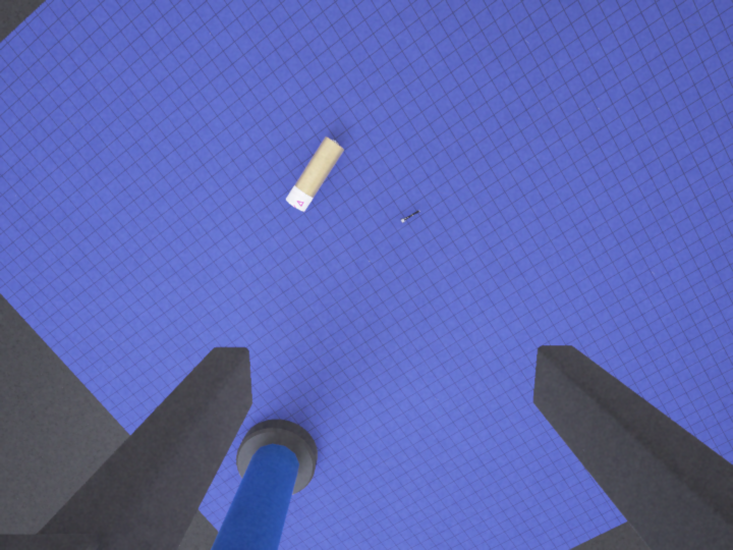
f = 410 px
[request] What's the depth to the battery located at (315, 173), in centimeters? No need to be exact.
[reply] 38 centimeters
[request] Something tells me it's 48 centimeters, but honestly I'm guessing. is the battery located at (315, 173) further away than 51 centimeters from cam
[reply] no
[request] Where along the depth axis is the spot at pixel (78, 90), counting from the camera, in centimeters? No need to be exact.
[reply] 39 centimeters
